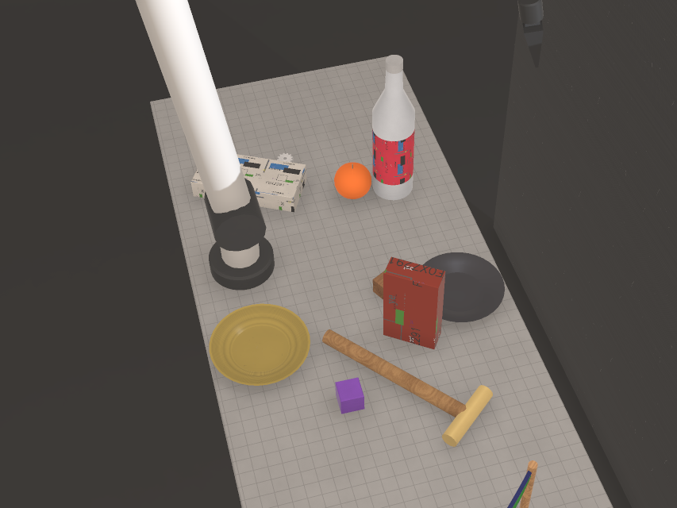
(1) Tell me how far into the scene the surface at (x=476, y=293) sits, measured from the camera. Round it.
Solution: approximately 1.8 m
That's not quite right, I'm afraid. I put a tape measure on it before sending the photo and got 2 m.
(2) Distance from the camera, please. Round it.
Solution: 2 m
